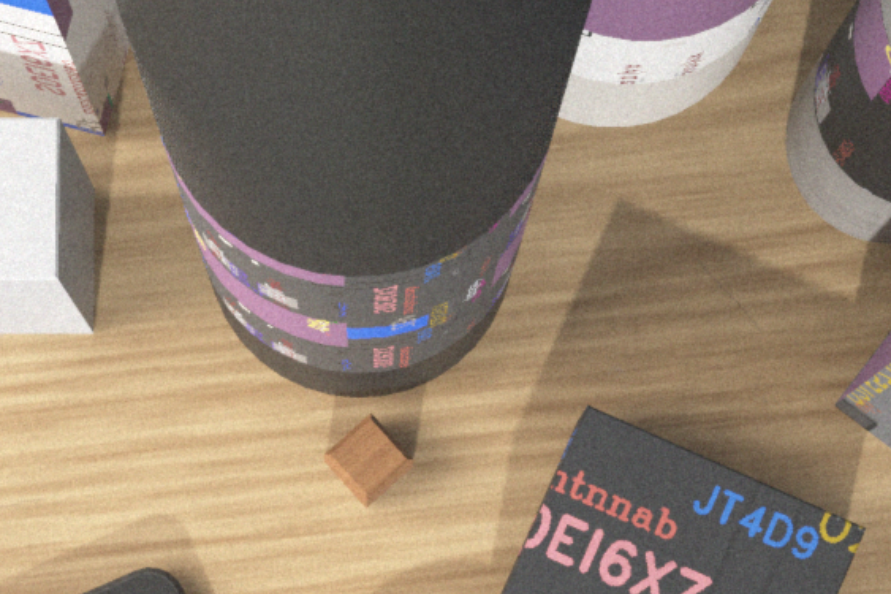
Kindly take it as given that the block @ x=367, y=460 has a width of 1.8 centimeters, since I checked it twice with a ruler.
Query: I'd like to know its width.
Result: It's 1.8 centimeters.
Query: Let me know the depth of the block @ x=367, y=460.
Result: The depth is 57.3 centimeters.
